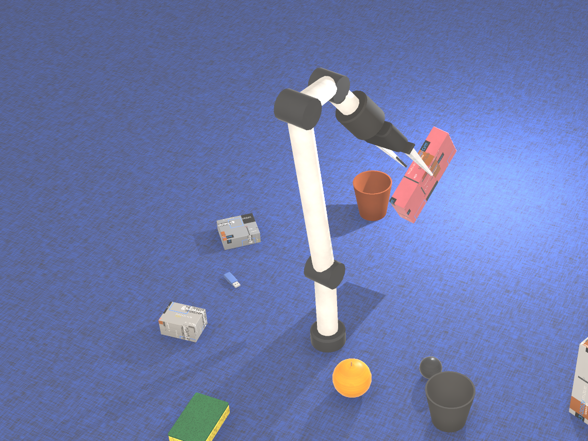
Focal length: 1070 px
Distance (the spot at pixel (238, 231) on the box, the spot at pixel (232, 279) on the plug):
0.14 meters.
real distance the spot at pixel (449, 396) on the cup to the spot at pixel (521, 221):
0.56 meters.
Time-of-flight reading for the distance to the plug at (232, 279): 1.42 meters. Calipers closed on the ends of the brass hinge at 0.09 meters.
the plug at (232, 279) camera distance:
1.42 meters.
